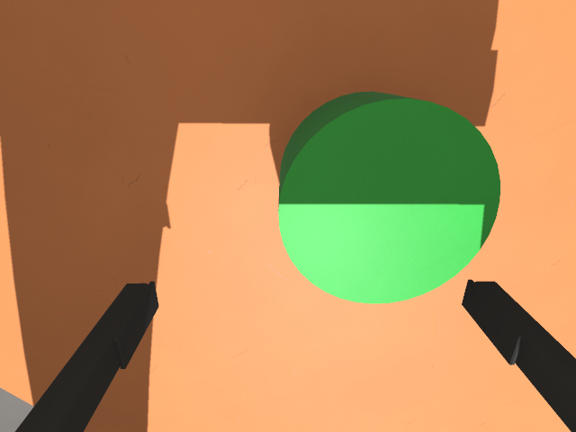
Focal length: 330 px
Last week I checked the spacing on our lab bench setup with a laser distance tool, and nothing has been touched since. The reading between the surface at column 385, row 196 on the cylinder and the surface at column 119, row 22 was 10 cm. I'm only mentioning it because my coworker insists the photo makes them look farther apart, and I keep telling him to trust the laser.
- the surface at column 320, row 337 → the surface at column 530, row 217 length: 10 cm
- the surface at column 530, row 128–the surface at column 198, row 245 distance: 14 cm
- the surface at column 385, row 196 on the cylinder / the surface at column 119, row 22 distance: 10 cm
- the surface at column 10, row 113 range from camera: 12 cm
